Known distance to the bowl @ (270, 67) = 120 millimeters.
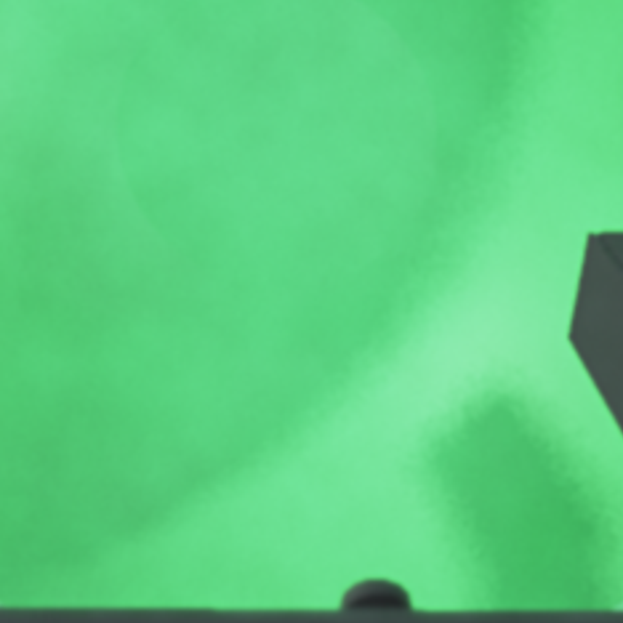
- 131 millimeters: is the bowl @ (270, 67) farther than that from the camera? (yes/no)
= no
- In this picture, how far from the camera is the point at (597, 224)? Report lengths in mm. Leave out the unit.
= 112
